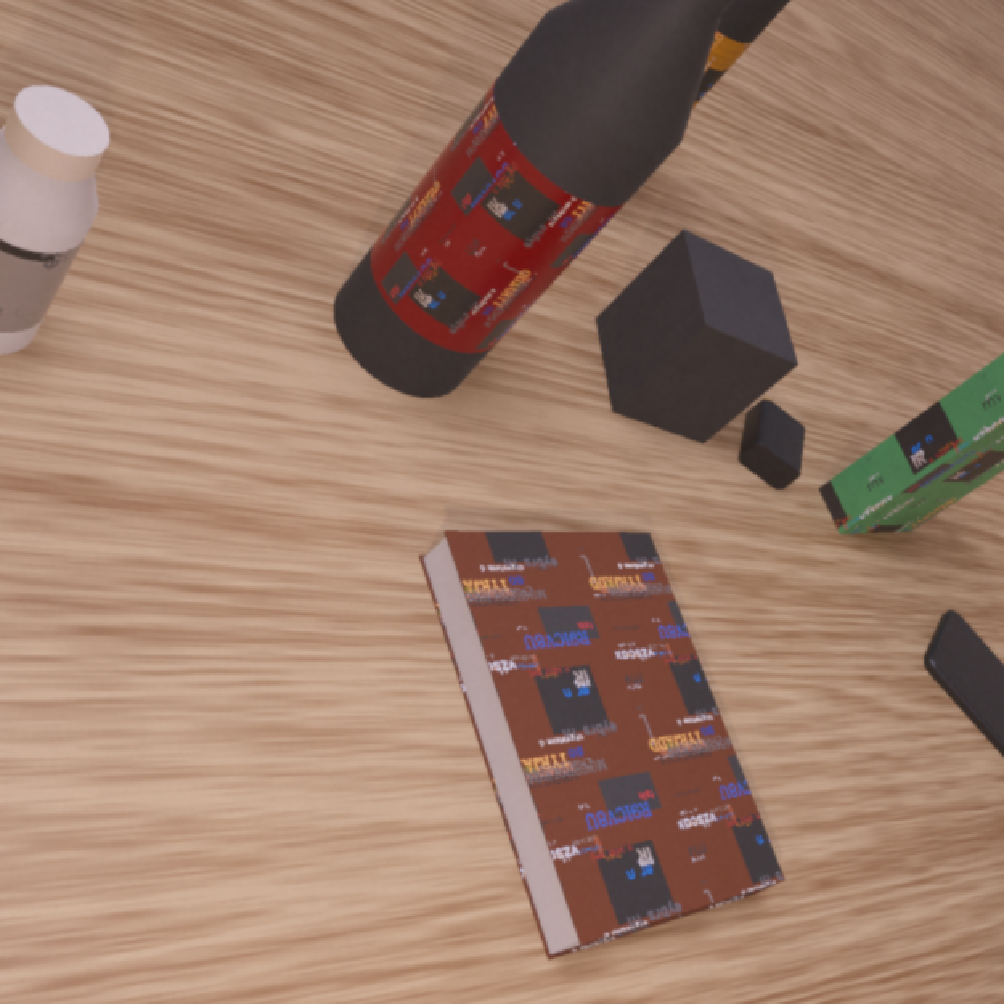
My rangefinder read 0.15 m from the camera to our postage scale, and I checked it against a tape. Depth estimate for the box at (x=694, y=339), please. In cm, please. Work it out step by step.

Real size ≈ 12.2 cm
Endpoints: (625, 415), (766, 270)
Size in the image = √((766 − 625)² + (415 − 270)²) = 202 px
Focal length ≈ 1220 px
Distance = focal length × real size ÷ size in the image = 1220 × 12.2 ÷ 202 = 73.7 cm
